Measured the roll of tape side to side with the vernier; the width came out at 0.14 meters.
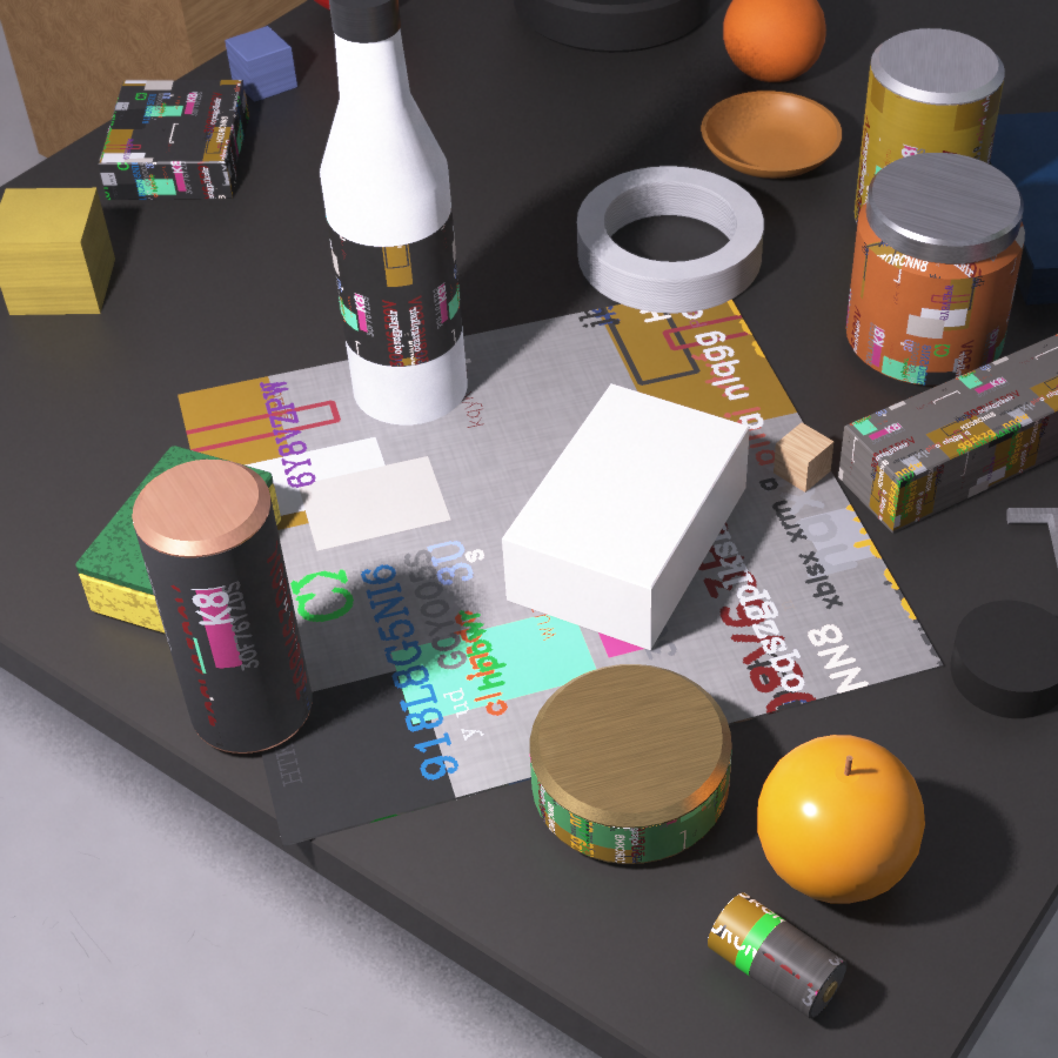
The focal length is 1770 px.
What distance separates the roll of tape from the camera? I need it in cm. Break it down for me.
True size = 14.0 cm (your figure)
Edges: (577, 239), (762, 239)
Apparent size = 762 - 577 = 185 px
Depth = focal length · true size / apparent size = 1770 · 14.0 / 185 = 133.9 cm
